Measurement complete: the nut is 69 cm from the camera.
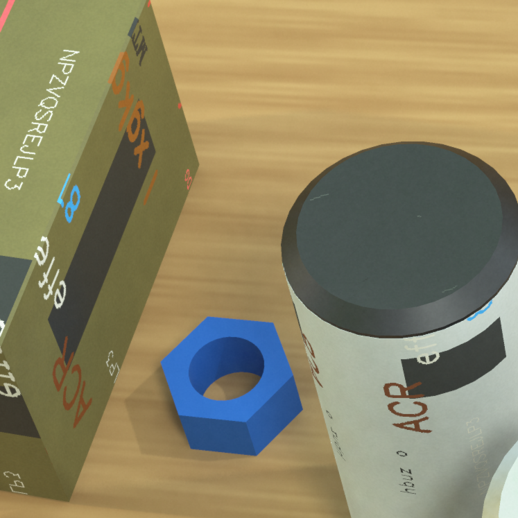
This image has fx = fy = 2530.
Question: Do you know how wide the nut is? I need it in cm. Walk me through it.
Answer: Depth ≈ 69.0 cm (your figure)
Edges: (175, 406), (289, 366)
Apparent size = √((289 - 175)² + (406 - 366)²) = 121 px
Real size = depth × apparent size / focal length = 69.0 × 121 / 2530 = 3.3 cm
